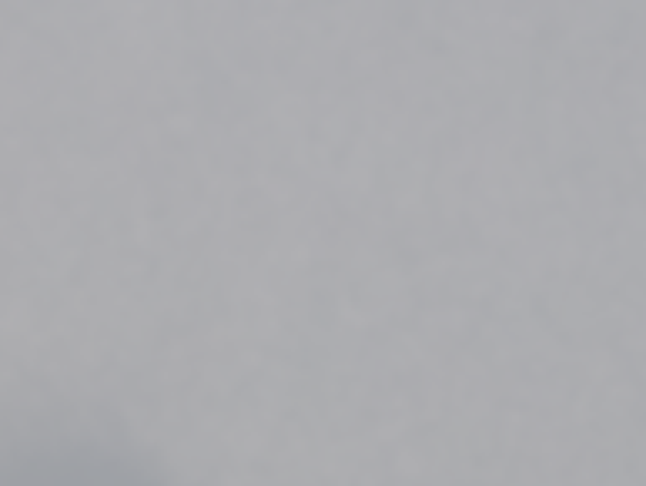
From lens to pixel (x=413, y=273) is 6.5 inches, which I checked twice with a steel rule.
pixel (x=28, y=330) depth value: 6.7 inches
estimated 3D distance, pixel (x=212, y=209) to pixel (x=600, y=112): 1.2 inches
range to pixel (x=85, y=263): 6.6 inches
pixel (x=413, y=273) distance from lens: 6.5 inches
